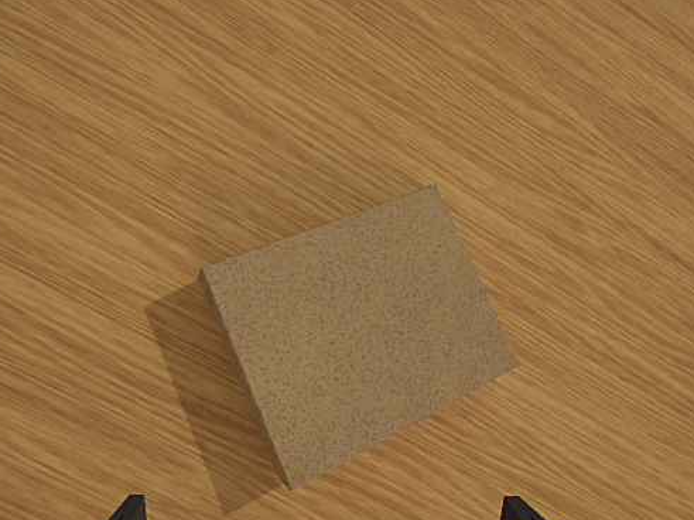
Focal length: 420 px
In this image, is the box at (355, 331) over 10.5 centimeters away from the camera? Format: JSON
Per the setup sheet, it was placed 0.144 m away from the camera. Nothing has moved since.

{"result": true}

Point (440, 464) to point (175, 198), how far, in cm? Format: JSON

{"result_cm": 14.4}

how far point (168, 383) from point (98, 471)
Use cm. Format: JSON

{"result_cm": 3.4}

